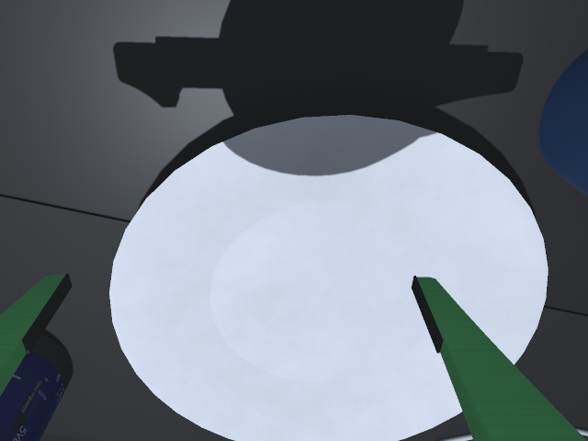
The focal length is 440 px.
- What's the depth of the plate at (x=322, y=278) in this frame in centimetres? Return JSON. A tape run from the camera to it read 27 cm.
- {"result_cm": 27}
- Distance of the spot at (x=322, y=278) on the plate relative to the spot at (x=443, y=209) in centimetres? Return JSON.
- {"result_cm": 8}
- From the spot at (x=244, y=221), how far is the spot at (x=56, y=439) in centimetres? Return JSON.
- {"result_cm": 26}
